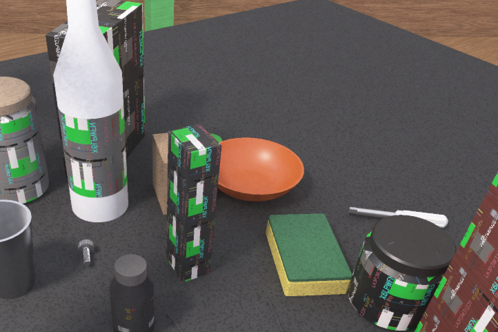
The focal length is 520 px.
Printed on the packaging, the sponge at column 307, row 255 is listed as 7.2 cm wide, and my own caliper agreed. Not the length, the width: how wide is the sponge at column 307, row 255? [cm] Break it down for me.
True size = 7.2 cm (as stated)
Answer: 7.2 cm
